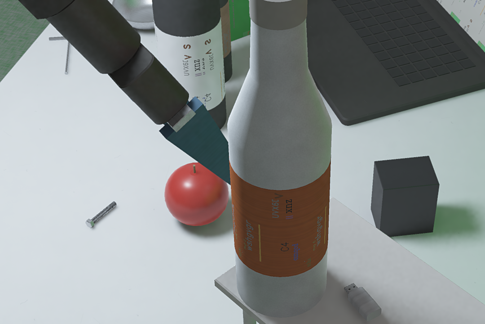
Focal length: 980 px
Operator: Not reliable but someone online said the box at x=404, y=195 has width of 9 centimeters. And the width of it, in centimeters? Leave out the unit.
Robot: 8
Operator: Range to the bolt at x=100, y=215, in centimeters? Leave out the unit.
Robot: 109
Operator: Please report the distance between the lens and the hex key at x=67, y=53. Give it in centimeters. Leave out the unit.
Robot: 132
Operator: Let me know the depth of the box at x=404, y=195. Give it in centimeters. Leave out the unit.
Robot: 103
